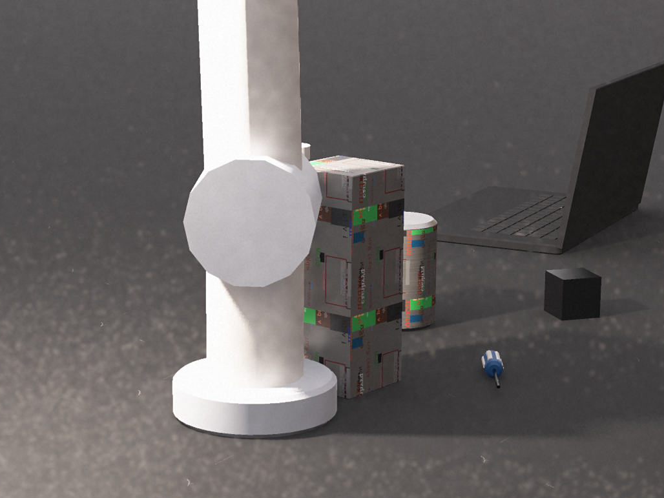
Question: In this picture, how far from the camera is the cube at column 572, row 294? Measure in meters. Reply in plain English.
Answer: Seen from the camera, the cube at column 572, row 294 lies at a depth of 1.9 m.

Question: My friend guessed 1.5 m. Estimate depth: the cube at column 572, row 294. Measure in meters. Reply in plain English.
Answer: The z-distance from the camera to the cube at column 572, row 294 is 1.9 m.

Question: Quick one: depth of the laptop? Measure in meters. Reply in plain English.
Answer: The z-distance from the camera to the laptop is 2.2 m.

